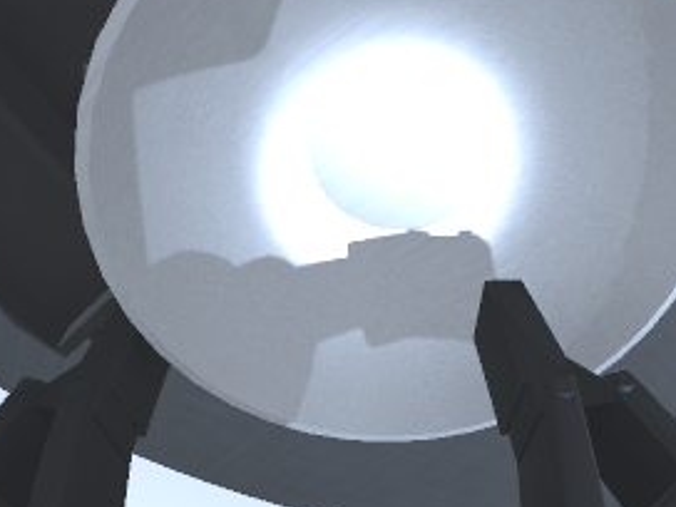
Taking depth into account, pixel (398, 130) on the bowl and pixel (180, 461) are 8.2 inches apart.
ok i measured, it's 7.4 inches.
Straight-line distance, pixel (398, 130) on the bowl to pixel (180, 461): 7.4 inches.
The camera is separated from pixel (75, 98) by 3.9 inches.
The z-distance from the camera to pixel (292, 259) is 4.5 inches.
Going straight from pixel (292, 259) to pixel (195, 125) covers 1.7 inches.
